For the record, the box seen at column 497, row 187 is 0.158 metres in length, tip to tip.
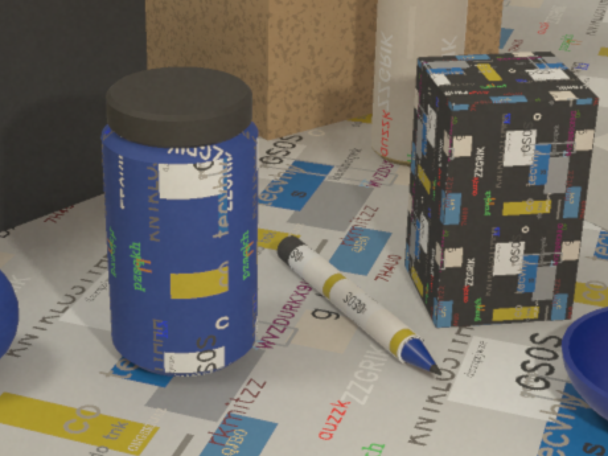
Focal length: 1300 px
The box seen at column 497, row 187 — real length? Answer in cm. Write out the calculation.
Actual size ≈ 15.8 cm (from the question)
Answer: 15.8 cm
